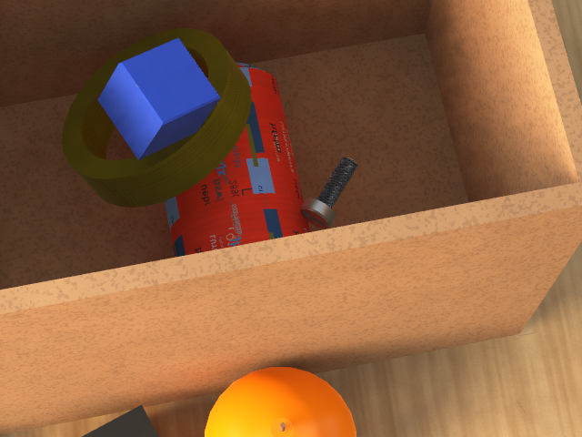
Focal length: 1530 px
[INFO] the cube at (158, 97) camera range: 70cm
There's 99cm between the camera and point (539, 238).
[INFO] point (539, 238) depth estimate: 99cm
